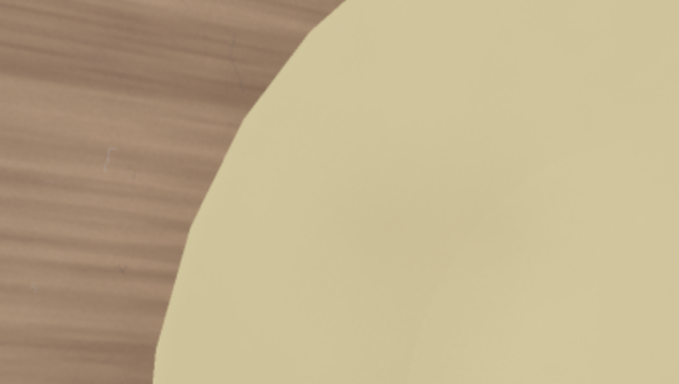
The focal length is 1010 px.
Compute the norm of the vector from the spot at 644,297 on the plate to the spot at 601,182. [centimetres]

~2.9cm.

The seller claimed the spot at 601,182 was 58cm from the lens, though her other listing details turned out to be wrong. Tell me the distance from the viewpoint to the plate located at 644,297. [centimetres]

~22.9cm.

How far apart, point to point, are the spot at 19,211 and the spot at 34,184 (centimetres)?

~0.6cm.

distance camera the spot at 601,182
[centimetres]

~23.1cm.

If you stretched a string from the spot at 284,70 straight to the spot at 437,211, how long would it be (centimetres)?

~4.6cm.

